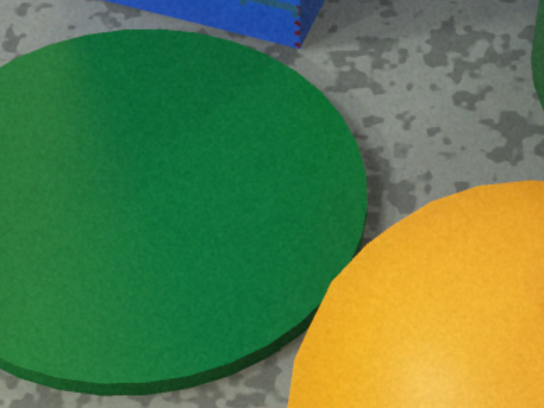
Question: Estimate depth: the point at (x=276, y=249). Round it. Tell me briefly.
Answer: 0.33 m.

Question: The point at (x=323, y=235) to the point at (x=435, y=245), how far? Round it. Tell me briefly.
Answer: About 0.08 m.

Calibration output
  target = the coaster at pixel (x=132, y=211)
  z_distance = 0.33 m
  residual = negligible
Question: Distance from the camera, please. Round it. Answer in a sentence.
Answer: It's 0.33 m.

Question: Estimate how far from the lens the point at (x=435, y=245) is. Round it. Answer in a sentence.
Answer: The depth is 0.24 m.

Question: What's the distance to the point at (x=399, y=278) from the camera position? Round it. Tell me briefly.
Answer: Depth: 0.24 m.

